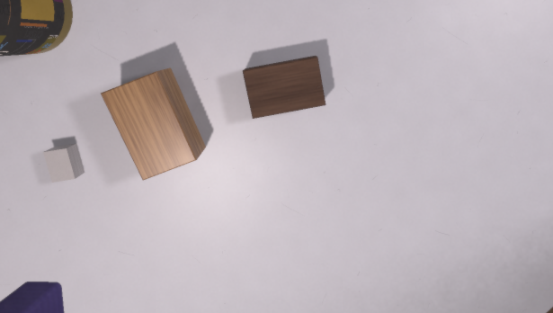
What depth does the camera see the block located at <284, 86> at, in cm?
37.3 cm.
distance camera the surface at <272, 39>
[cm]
39.5 cm.
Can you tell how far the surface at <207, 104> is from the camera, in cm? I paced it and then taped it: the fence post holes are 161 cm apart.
40.8 cm.
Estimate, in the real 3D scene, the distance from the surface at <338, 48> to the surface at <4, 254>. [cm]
34.4 cm.
